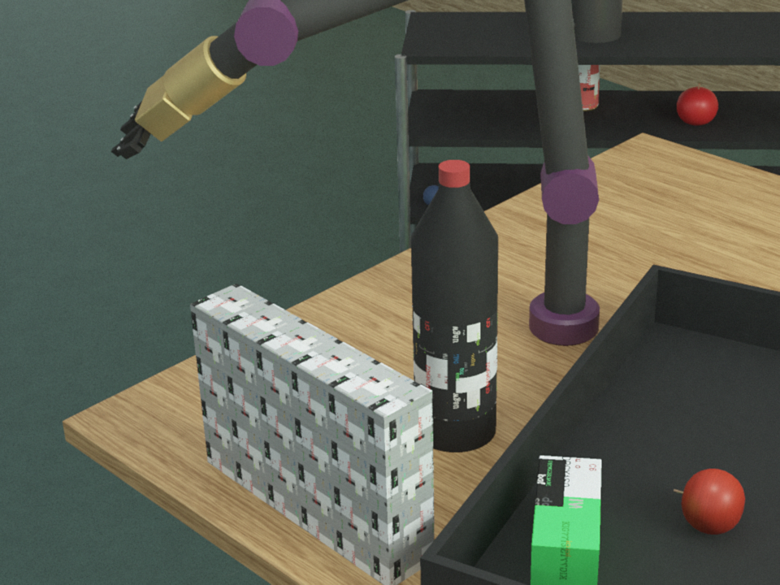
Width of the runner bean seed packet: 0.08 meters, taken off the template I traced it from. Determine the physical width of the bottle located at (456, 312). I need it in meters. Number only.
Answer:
0.09
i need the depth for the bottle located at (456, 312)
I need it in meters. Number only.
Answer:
1.39
